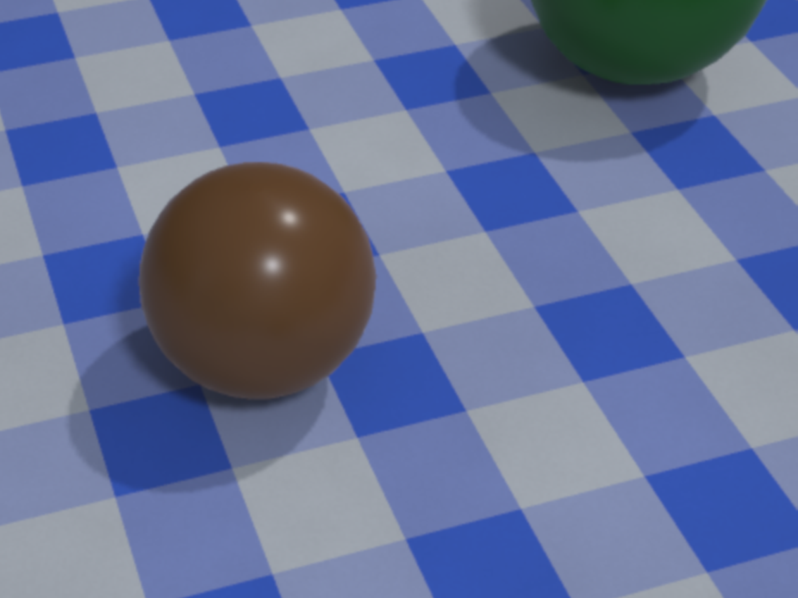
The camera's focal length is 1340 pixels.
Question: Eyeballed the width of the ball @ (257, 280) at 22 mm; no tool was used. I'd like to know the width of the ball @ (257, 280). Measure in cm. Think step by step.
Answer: Depth ≈ 21.8 cm
Edge pixels: (140, 280), (374, 280)
Size in pixels = 374 − 140 = 234 px
True size = depth × size in pixels / focal length = 21.8 × 234 / 1340 = 3.8 cm
